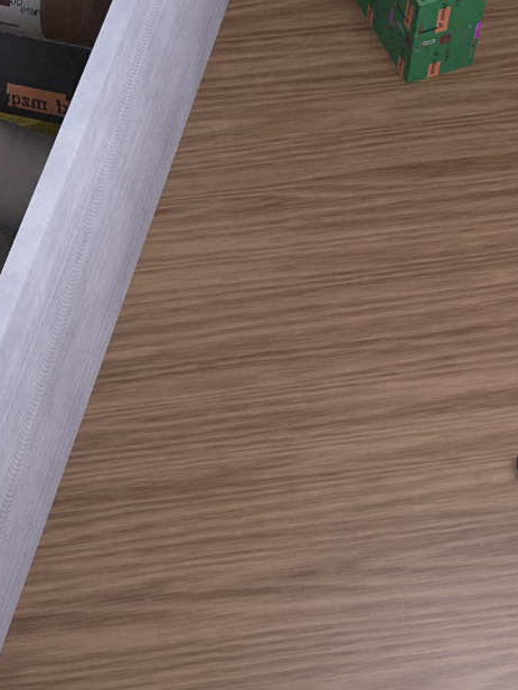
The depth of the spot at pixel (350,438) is 37 inches.
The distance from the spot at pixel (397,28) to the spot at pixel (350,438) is 14 inches.
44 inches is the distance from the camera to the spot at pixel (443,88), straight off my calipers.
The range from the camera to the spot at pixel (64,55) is 37 inches.
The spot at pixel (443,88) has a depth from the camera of 44 inches.
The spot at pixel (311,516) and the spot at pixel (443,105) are 15 inches apart.
